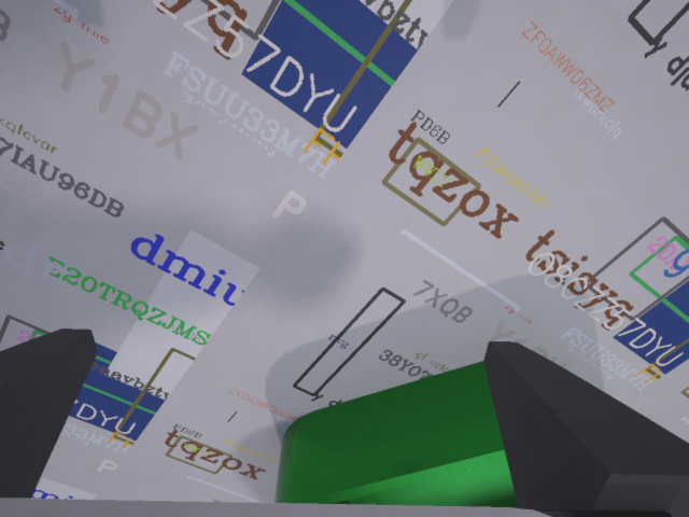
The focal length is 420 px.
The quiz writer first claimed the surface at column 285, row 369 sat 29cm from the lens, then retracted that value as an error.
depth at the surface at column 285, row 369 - 21.7cm
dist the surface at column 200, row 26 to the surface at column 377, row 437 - 18.4cm
